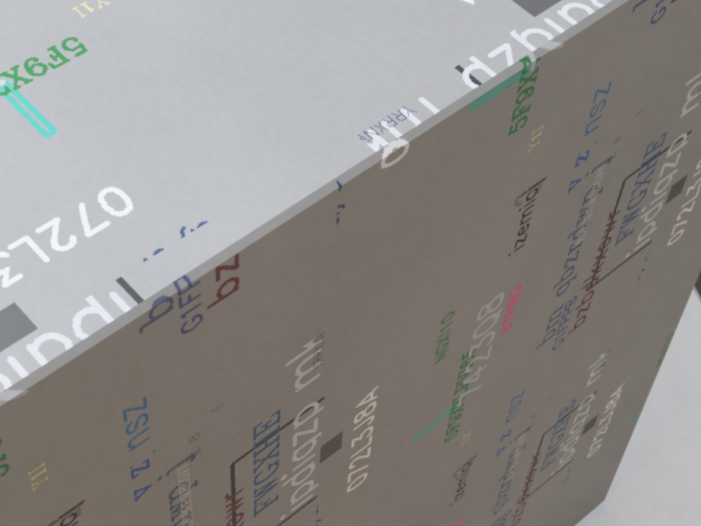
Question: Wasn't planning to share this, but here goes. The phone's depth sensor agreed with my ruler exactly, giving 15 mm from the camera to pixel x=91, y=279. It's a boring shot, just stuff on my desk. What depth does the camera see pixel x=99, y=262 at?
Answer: 14.7 cm

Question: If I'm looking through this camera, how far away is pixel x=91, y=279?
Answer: About 14.6 cm, going by the photo. Is 15 mm a typo?

